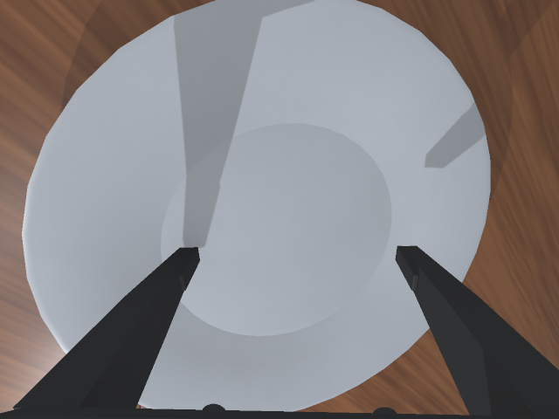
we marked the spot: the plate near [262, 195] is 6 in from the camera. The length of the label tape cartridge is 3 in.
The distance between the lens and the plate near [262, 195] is 6 in.
